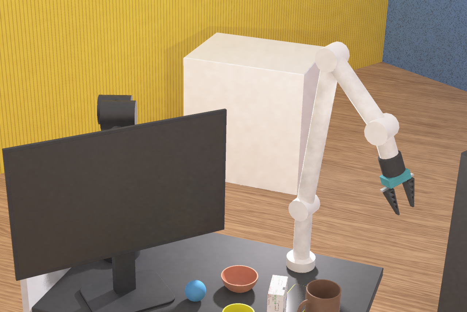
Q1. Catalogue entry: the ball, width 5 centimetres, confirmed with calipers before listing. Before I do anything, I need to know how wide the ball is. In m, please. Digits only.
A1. 0.05

